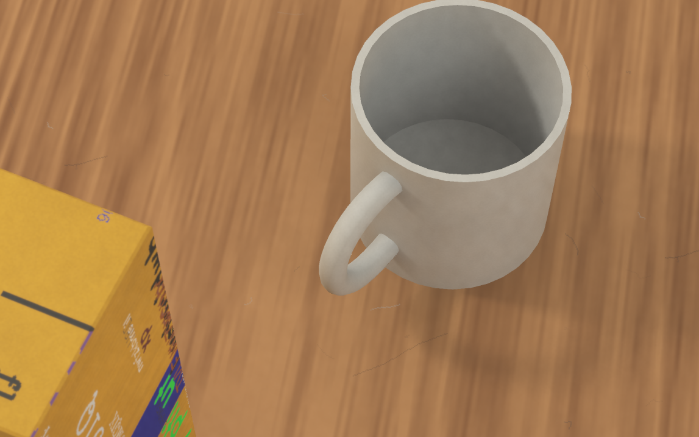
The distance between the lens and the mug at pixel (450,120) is 66.8 centimetres.
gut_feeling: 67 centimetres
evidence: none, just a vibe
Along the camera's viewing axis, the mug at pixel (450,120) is 66.8 centimetres out.
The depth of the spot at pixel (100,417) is 43.6 centimetres.
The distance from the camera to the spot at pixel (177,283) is 63.6 centimetres.
